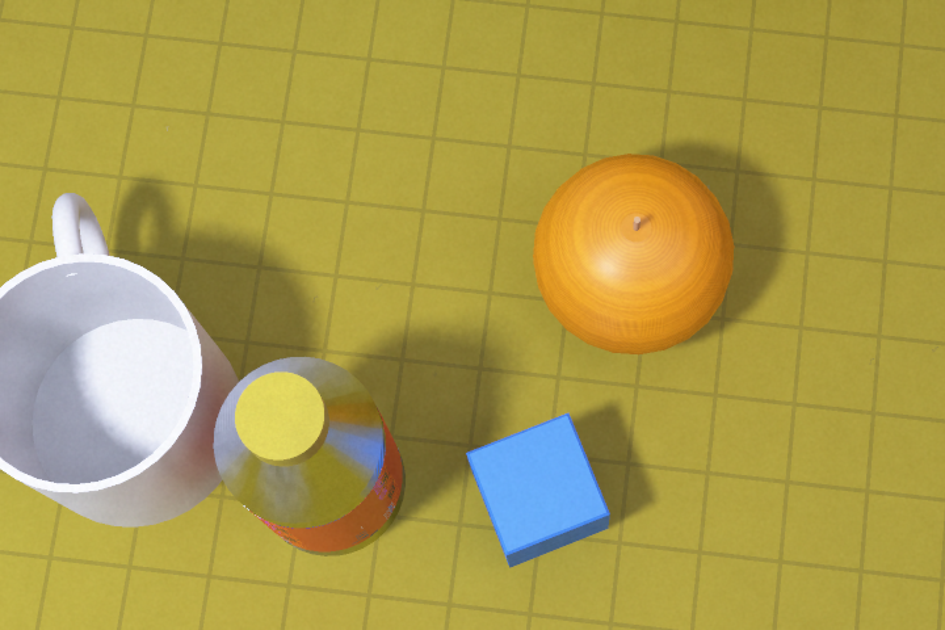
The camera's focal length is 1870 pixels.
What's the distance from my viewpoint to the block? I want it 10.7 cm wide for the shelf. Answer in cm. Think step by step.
Real size ≈ 4.3 cm
Opposite edges: (487, 510), (590, 469)
Size in pixels = √((590 − 487)² + (510 − 469)²) = 111 px
Distance from the camera = focal length × real size / size in pixels = 1870 × 4.3 / 111 = 72.4 cm
